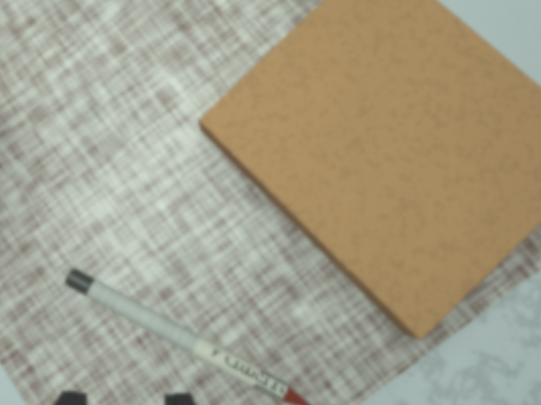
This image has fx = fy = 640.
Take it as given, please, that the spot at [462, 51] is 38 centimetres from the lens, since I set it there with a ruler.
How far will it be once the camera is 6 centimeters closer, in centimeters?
32
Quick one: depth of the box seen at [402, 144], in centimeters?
37.3
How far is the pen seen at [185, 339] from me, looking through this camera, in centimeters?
37.7
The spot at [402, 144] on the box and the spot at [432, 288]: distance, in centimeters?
7.8
